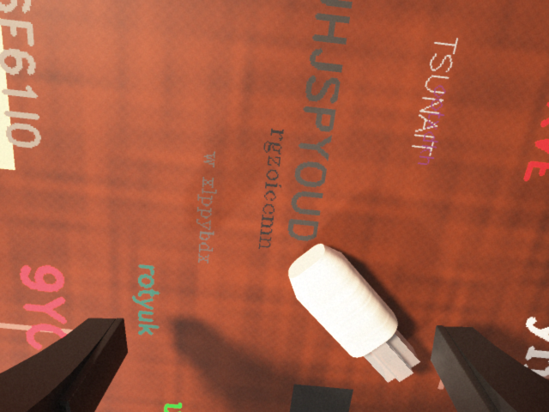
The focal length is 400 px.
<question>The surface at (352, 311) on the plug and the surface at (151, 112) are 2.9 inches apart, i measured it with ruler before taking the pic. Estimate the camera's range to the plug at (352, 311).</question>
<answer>approximately 4.2 inches</answer>
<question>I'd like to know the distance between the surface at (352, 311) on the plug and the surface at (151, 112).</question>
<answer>2.9 inches</answer>
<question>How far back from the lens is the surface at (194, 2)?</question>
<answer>approximately 3.7 inches</answer>
